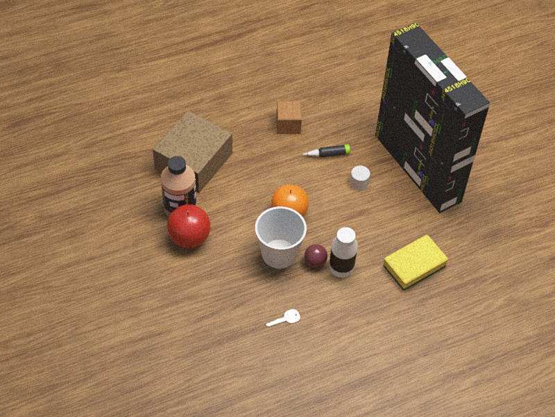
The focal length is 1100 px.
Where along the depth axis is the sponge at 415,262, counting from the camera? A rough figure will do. 1.9 m.
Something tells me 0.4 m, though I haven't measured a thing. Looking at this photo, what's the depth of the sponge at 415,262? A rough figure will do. 1.9 m.
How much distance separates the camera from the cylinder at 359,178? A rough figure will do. 1.9 m.
